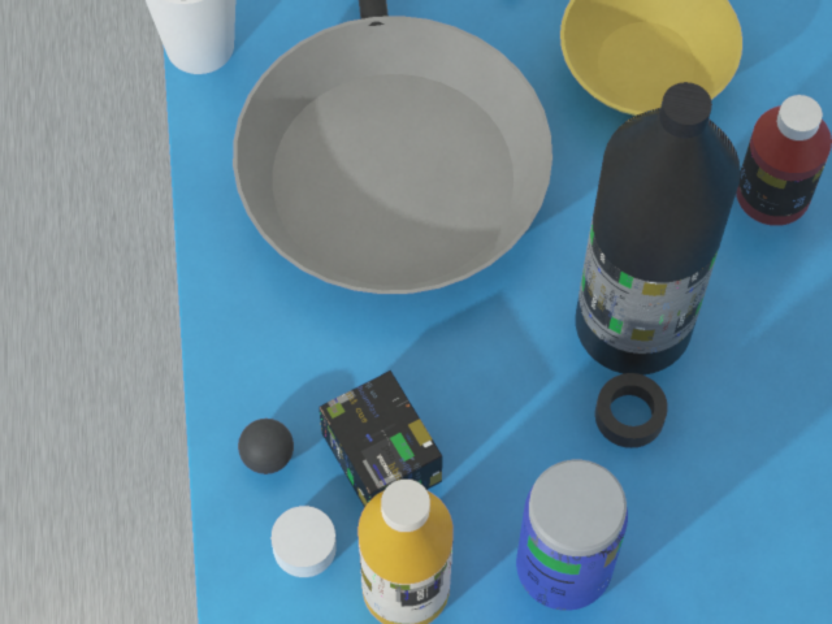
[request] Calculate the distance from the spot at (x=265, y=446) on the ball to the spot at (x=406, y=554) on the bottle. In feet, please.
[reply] 0.6
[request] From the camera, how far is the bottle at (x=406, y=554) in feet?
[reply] 4.1
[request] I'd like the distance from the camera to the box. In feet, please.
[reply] 4.5
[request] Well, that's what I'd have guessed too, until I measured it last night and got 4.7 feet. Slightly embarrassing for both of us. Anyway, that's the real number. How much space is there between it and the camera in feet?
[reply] 4.7
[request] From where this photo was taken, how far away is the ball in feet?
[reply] 4.7
